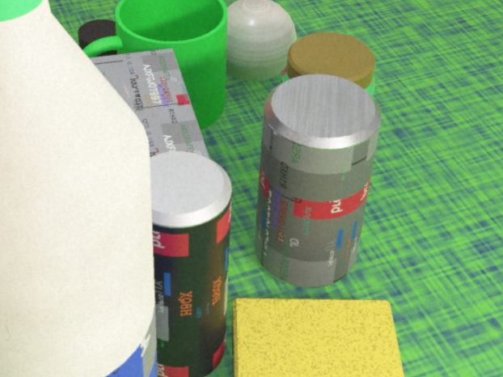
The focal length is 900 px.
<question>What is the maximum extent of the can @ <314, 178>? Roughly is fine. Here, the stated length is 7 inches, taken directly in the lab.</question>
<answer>7 inches</answer>
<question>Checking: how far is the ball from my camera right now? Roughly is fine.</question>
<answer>36 inches</answer>
